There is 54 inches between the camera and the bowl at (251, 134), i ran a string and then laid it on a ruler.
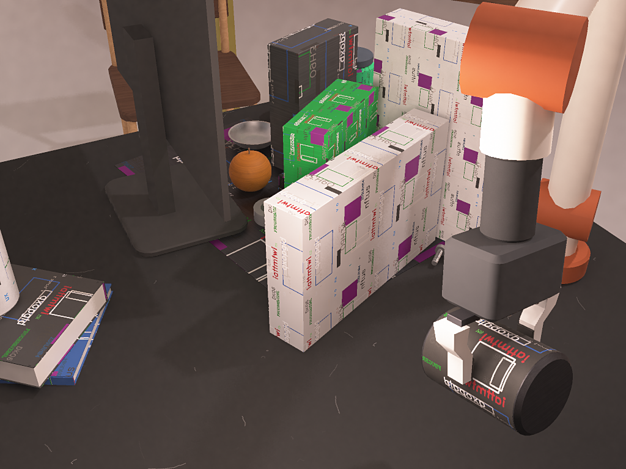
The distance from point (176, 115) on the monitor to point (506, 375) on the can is 22.9 inches.
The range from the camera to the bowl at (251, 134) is 54 inches.
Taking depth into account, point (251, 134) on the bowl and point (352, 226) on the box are 21.2 inches apart.
